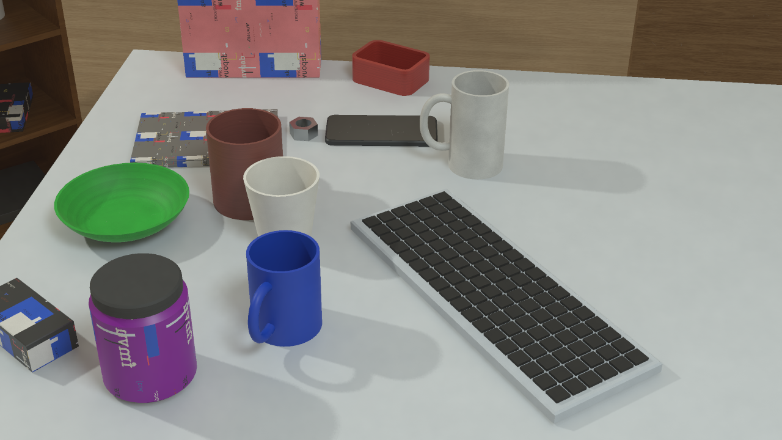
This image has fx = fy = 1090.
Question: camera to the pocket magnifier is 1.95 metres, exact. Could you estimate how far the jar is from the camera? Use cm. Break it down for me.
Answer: Actual size: about 8.4 cm
Endpoints: (95, 336), (190, 319)
Apparent size = sqrt((190 - 95)^2 + (336 - 319)^2) = 97 px
Depth = focal length * actual size / apparent size = 1090 * 8.4 / 97 = 94.4 cm
